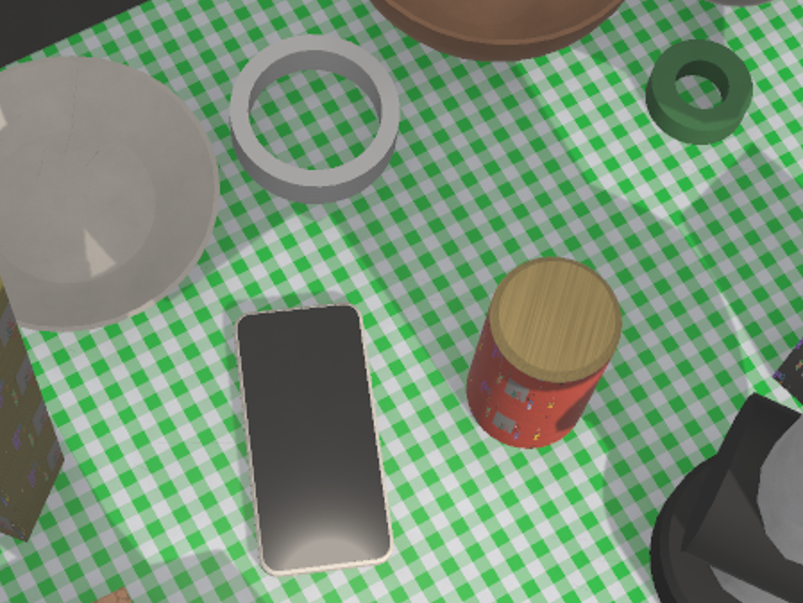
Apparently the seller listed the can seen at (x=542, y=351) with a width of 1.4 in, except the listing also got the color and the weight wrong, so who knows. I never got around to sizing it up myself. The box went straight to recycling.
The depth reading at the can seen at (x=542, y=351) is 35.7 in.
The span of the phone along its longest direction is 5.7 in.
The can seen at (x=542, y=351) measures 2.5 in across.
